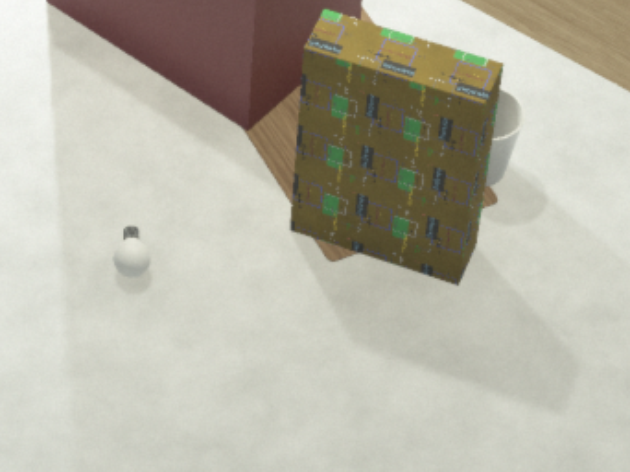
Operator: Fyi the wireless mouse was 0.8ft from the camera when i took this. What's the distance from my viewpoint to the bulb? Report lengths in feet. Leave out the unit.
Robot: 10.1
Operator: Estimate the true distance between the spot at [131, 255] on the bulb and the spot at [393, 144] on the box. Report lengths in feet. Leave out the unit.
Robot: 1
